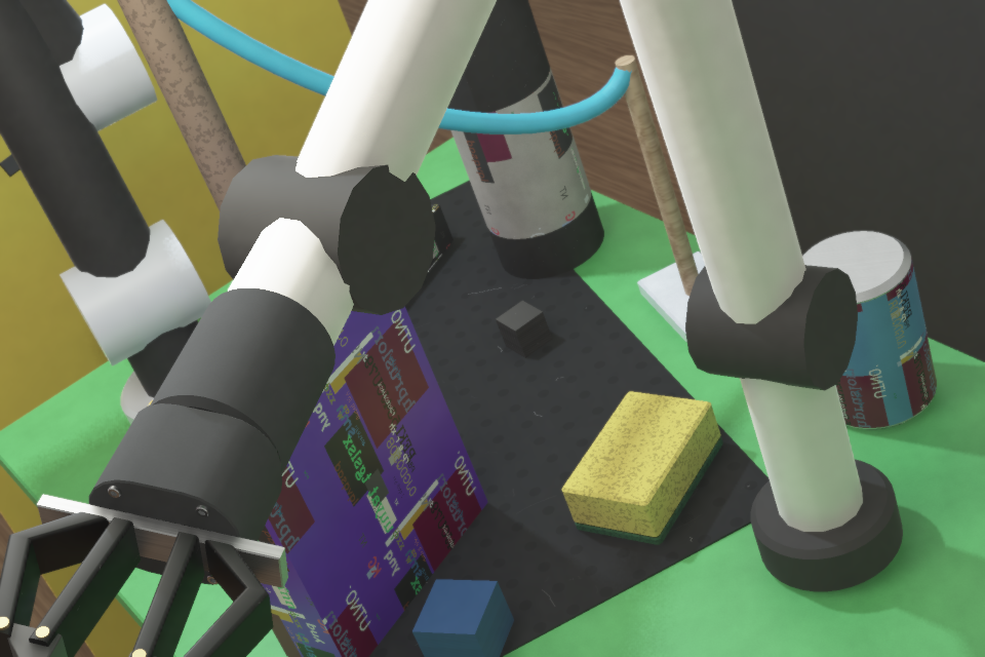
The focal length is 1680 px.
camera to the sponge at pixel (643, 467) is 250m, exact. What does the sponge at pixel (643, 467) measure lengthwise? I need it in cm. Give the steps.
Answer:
250m can't be right, so I'll go by the picture.
Distance ≈ 108.5 cm
Endpoints: (601, 533), (683, 399)
Apparent size = √((683 - 601)² + (533 - 399)²) = 157 px
True size = distance × apparent size / focal length = 108.5 × 157 / 1680 = 10.1 cm
